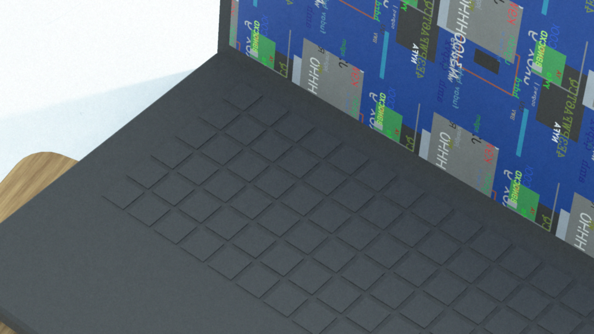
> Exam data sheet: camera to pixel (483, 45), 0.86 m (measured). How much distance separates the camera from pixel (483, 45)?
0.86 m.
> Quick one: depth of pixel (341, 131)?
0.942 m.
